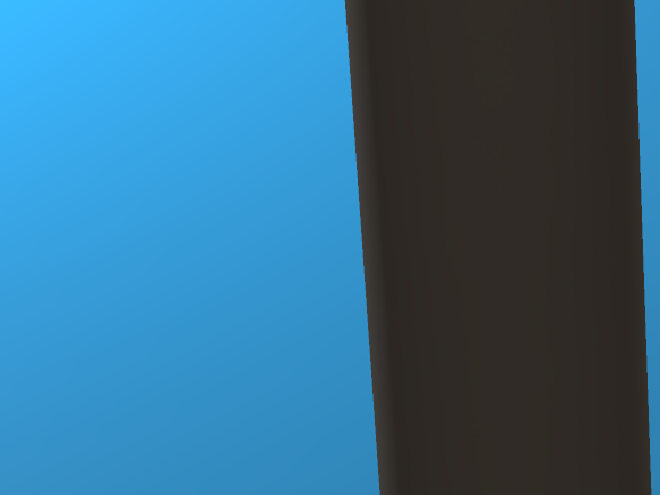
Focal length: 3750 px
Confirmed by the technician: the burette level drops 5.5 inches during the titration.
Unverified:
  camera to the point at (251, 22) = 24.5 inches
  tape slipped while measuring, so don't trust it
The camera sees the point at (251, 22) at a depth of 63.4 inches.
